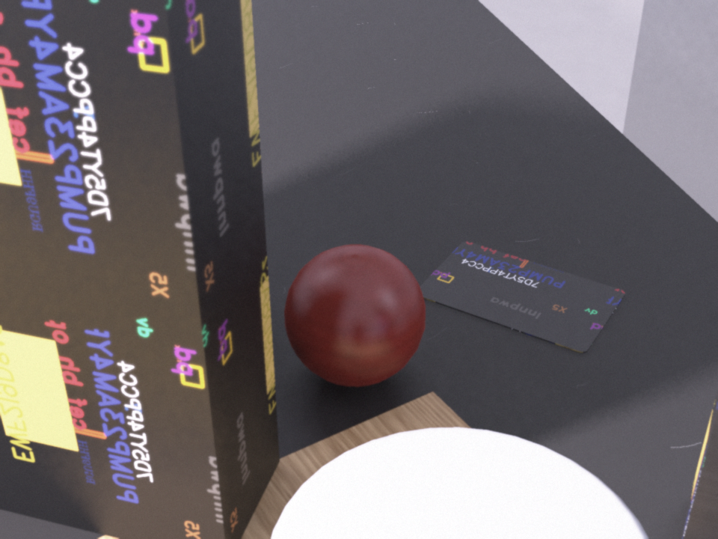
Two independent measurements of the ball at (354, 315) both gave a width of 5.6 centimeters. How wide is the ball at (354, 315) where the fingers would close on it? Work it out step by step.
Real span = 5.6 cm (from the question)
There's nothing to calculate: the width is 5.6 cm.
